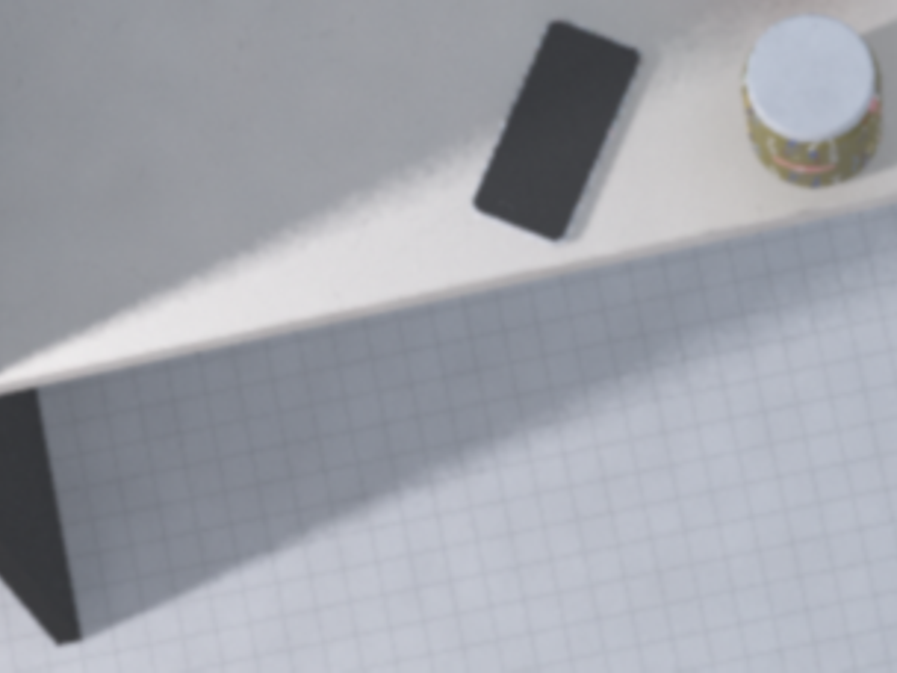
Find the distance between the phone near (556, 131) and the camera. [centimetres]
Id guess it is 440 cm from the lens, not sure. It's roughly 387 cm from the lens.
